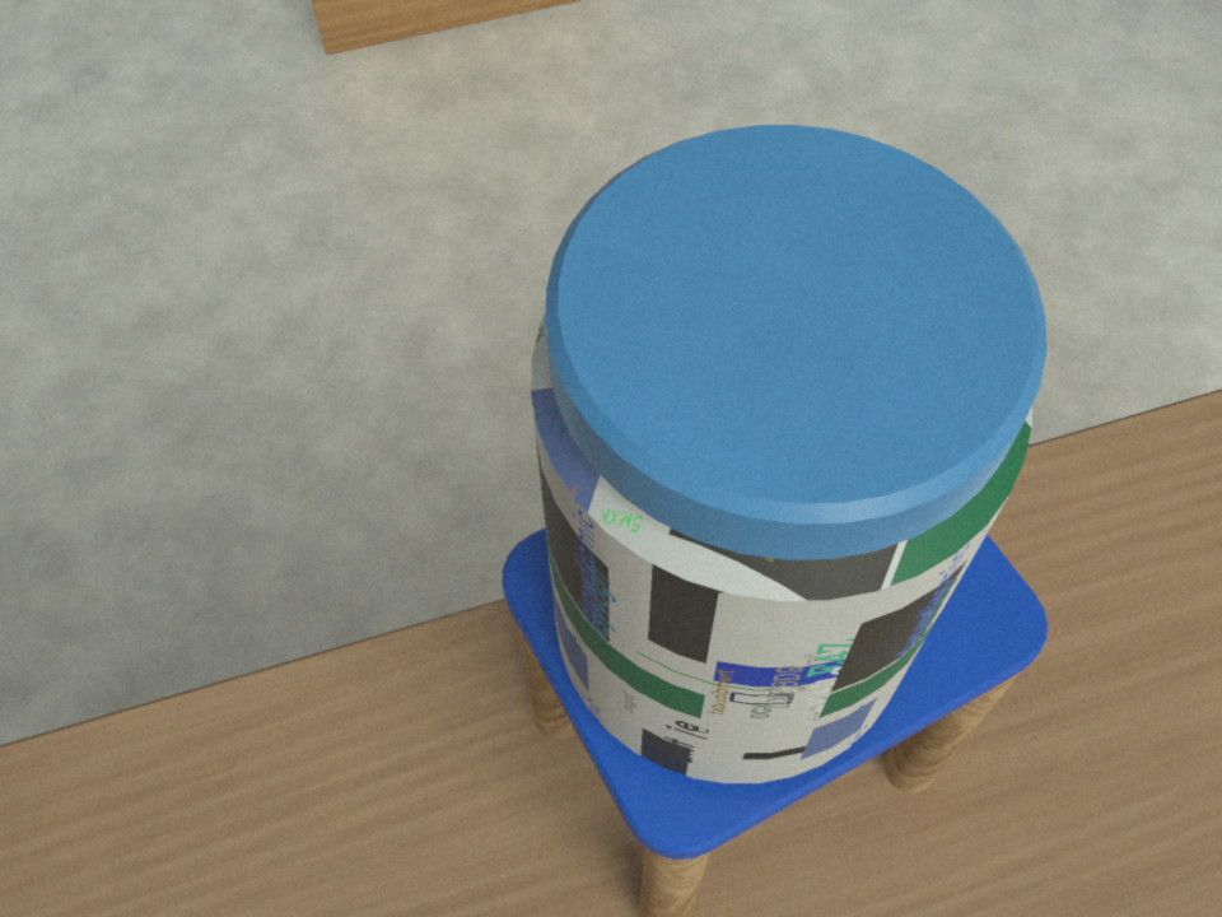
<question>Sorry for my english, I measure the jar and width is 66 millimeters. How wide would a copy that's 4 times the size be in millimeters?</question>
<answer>264 millimeters</answer>
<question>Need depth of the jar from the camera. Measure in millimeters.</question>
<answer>around 146 millimeters</answer>
